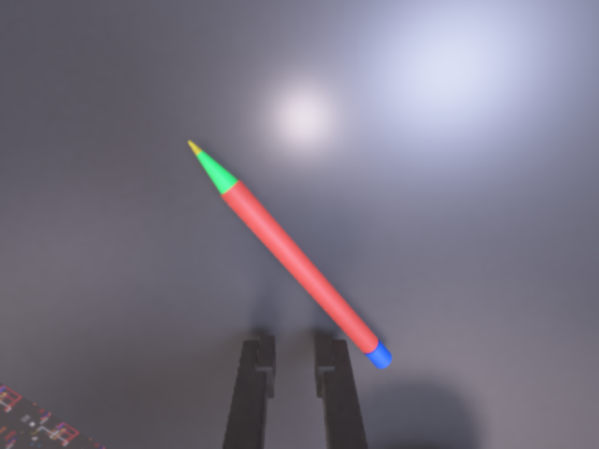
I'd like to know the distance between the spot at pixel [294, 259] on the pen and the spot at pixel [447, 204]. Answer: 5.7 cm
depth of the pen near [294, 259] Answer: 10.9 cm
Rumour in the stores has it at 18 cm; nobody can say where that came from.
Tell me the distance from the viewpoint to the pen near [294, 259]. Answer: 10.9 cm
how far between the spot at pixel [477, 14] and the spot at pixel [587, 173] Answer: 6.5 cm
